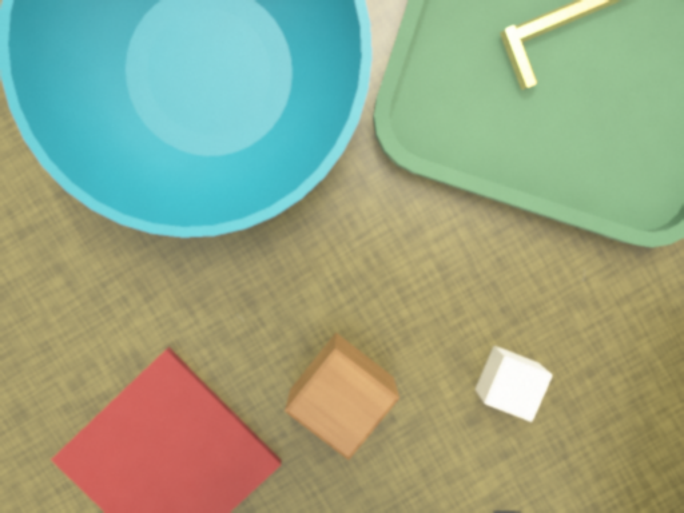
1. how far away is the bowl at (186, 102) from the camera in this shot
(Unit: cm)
23 centimetres
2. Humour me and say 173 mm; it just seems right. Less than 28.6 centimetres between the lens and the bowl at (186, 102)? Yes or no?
Yes
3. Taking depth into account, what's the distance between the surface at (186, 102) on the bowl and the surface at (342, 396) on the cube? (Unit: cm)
11.3 centimetres
